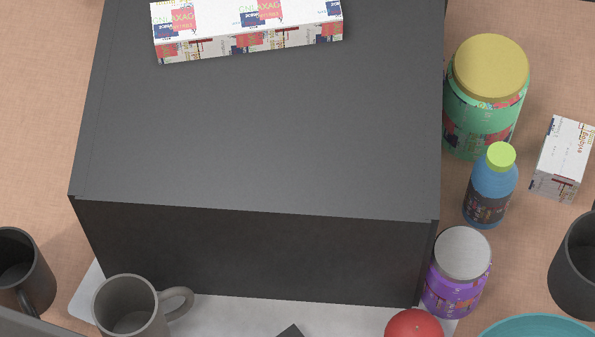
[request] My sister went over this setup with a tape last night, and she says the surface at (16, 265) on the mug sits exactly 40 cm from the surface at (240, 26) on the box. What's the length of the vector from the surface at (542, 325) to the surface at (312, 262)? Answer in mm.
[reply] 257
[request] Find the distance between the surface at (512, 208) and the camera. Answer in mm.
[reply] 1262
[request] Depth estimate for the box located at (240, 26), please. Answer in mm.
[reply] 1056
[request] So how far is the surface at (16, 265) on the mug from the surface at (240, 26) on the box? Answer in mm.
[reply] 400
